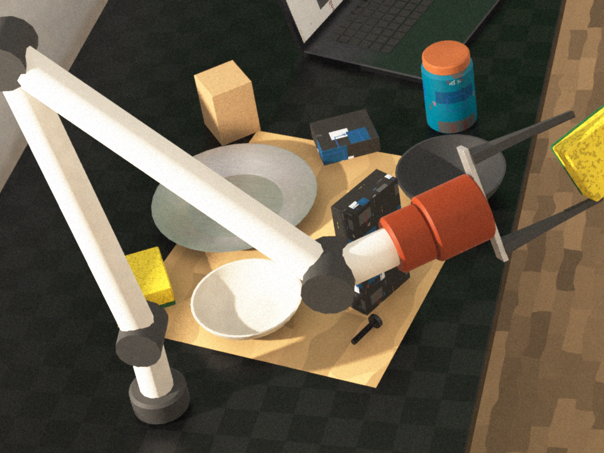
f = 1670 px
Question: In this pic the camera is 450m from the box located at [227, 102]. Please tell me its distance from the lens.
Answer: That 450m doesn't fit this picture. I'd estimate 2.42m.

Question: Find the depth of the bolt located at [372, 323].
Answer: 2.12m

